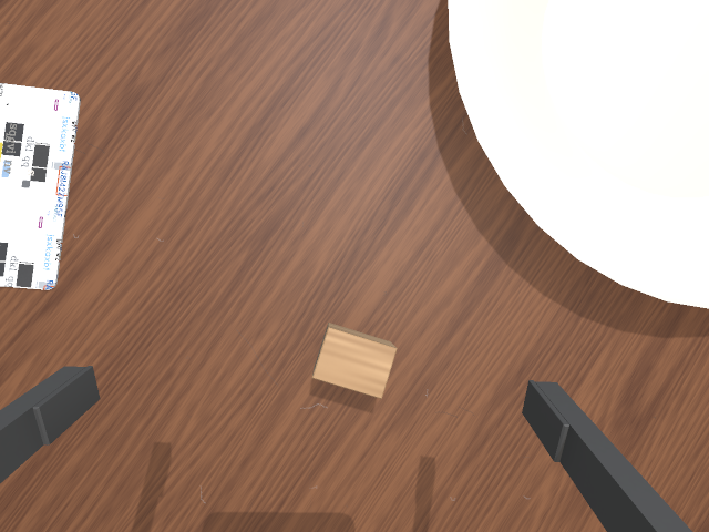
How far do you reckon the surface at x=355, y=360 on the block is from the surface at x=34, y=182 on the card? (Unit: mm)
About 155 mm
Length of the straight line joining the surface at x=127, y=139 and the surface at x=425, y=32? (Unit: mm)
About 145 mm
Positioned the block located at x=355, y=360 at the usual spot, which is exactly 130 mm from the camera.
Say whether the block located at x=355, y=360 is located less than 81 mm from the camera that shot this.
No
